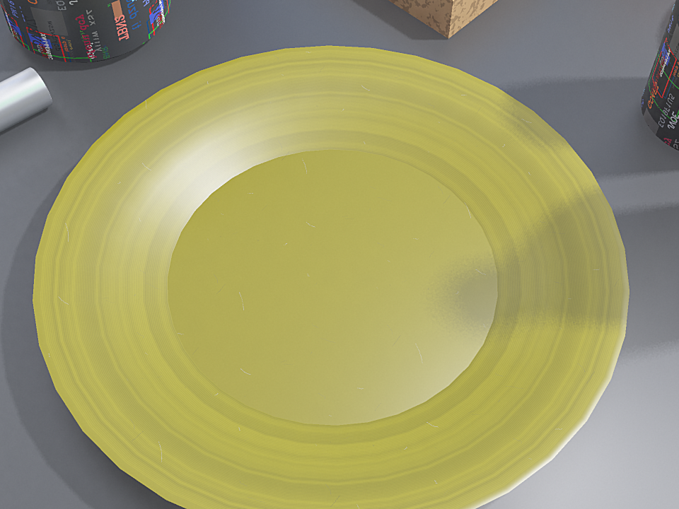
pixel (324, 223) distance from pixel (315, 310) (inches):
1.9
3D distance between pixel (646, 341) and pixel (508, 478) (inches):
4
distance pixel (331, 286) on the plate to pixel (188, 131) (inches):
4.2
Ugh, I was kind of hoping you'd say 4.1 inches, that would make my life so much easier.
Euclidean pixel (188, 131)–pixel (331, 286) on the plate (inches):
4.2
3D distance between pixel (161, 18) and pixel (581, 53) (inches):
8.8
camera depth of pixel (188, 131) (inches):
19.6
